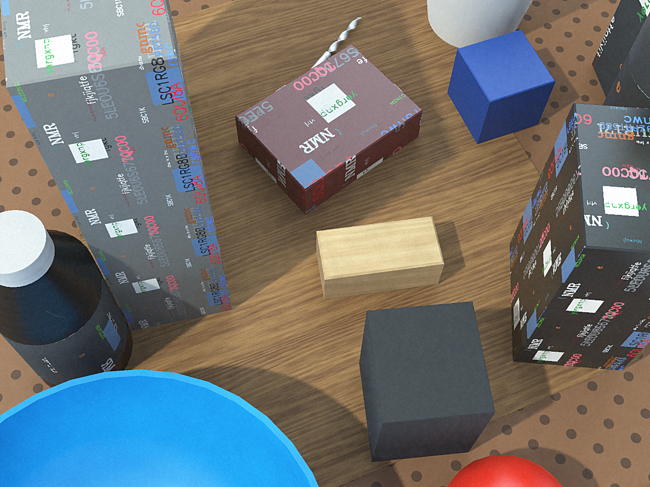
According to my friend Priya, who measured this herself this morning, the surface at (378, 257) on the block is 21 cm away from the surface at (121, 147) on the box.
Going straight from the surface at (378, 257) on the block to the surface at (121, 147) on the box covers 21 cm.
